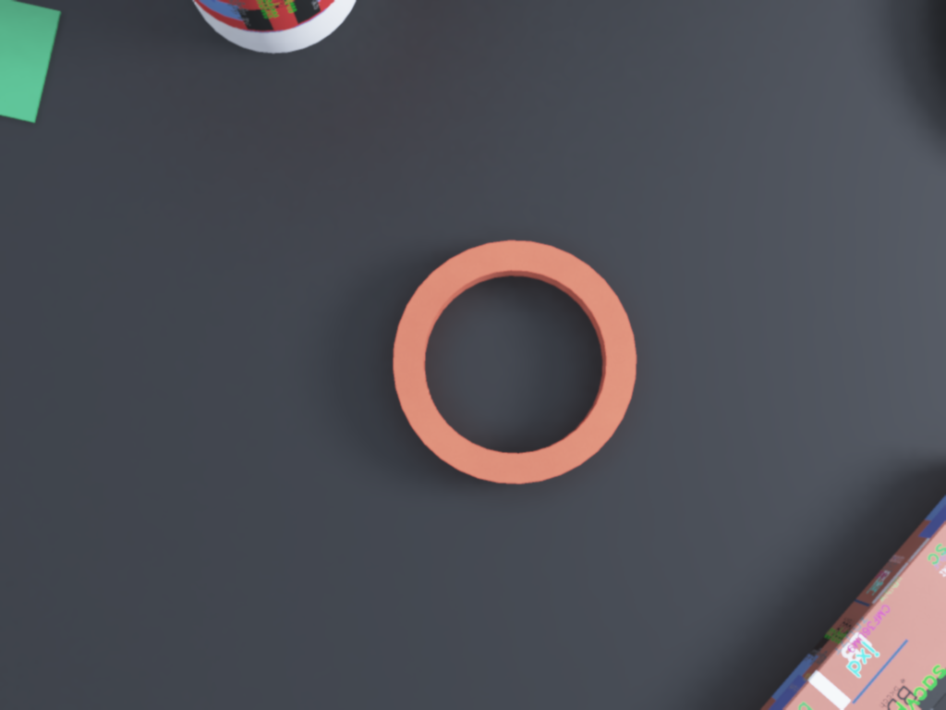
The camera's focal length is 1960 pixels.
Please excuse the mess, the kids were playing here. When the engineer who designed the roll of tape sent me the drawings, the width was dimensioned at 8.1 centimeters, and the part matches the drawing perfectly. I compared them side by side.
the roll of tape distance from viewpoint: 65.6 centimeters.
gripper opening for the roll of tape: 8.1 centimeters.
